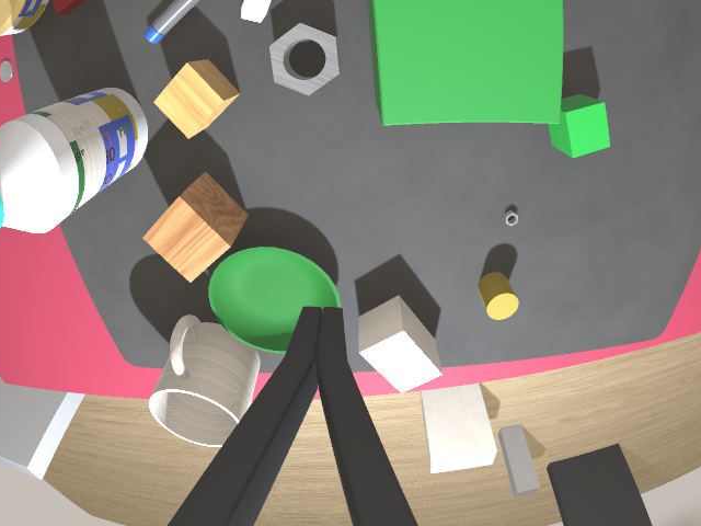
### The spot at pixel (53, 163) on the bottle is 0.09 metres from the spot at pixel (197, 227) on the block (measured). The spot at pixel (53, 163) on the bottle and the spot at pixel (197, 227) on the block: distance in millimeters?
90 millimeters

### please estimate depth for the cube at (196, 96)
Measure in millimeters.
approximately 173 millimeters

